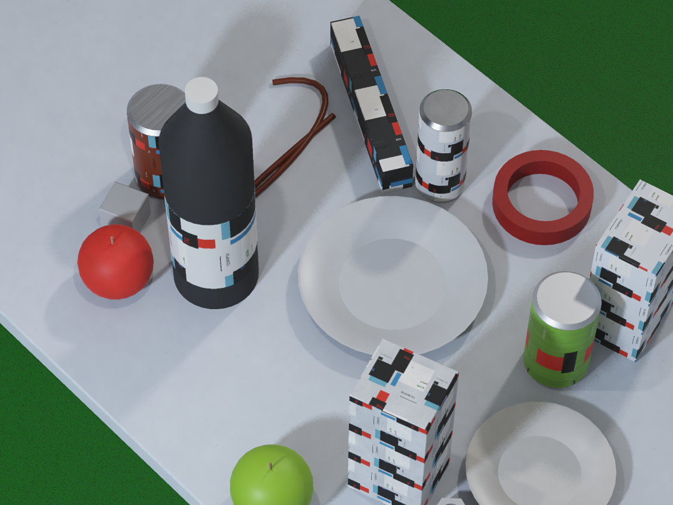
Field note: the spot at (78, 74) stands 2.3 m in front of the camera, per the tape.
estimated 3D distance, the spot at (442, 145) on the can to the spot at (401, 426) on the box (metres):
0.4
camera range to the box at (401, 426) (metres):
1.9
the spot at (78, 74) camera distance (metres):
2.3
